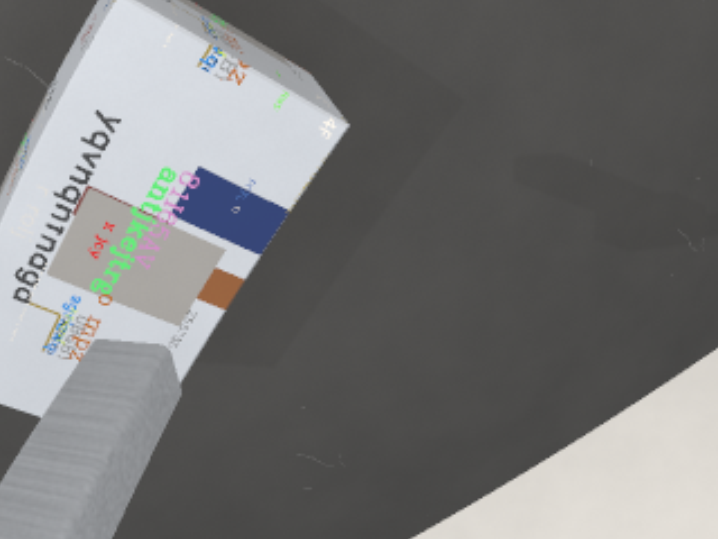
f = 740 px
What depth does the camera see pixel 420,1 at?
0.198 meters
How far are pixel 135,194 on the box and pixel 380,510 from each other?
0.205 meters
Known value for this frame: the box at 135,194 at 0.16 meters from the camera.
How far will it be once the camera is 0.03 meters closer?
0.13 meters
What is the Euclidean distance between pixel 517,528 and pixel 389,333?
0.434 meters
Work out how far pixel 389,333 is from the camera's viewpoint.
0.26 meters
